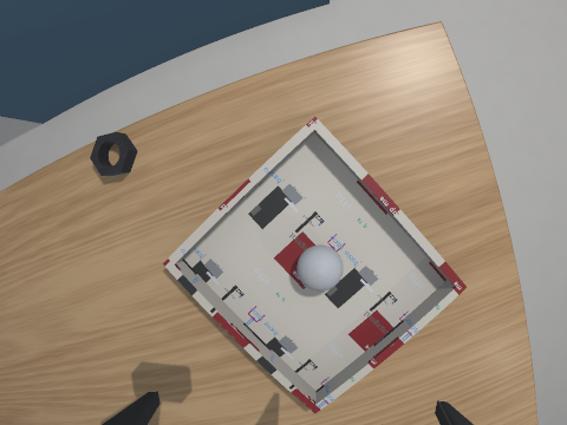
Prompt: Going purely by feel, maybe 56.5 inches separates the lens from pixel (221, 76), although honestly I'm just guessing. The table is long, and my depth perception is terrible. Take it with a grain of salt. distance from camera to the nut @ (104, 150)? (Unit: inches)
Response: Maybe 14 inches.

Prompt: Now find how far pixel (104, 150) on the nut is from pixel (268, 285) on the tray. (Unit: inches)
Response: roughly 8.1 inches

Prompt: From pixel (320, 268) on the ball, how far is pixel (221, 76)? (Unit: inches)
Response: It comes to 30.7 inches.

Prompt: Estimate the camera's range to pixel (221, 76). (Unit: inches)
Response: The camera is 37.7 inches from pixel (221, 76).

